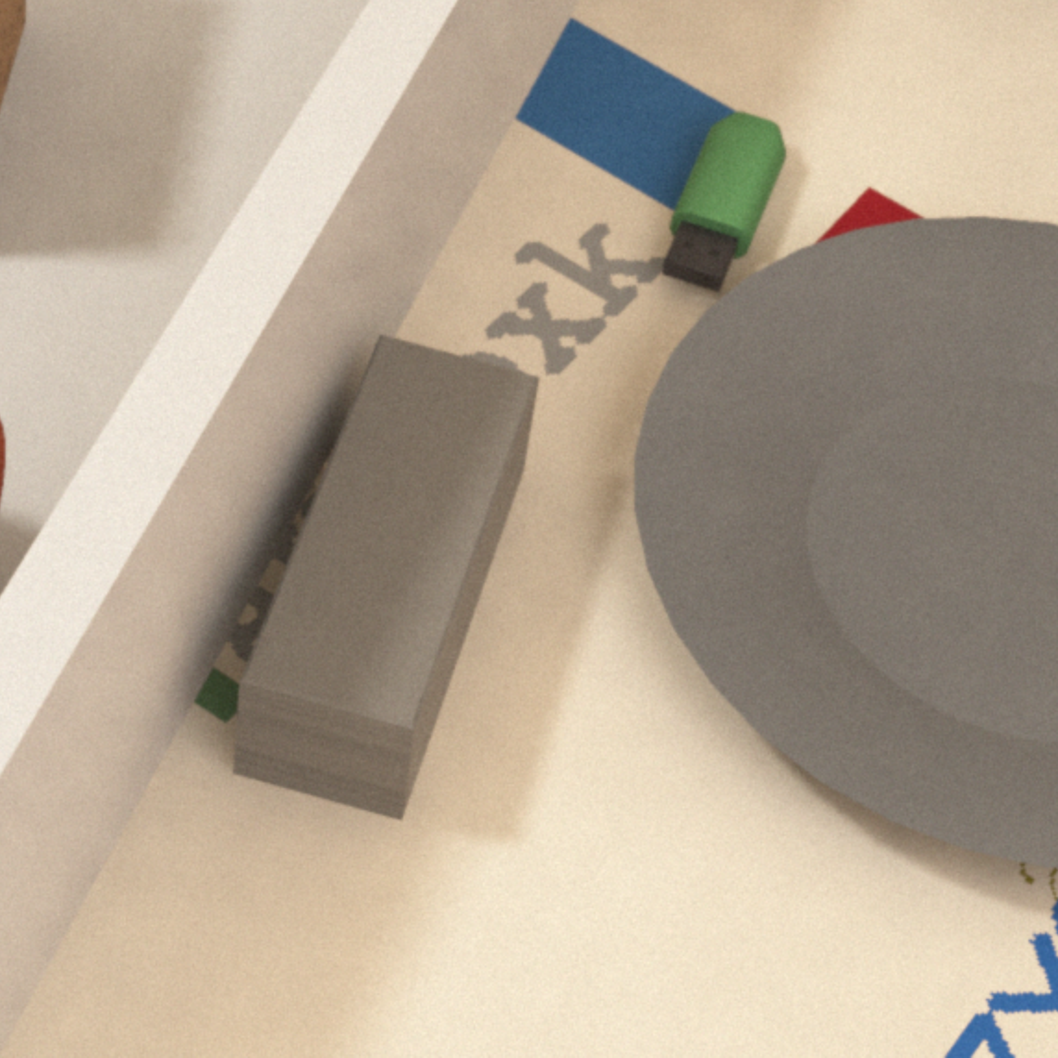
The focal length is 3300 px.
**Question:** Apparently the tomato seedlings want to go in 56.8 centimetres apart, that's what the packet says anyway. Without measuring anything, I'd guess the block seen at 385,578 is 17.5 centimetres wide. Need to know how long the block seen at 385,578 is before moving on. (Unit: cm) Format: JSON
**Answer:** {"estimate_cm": 8.5}

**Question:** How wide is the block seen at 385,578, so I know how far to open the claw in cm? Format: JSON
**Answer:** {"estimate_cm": 3.2}

